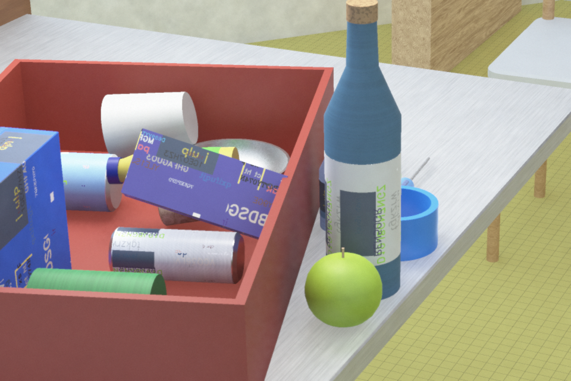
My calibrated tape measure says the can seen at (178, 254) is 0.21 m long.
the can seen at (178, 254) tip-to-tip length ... 0.21 m.
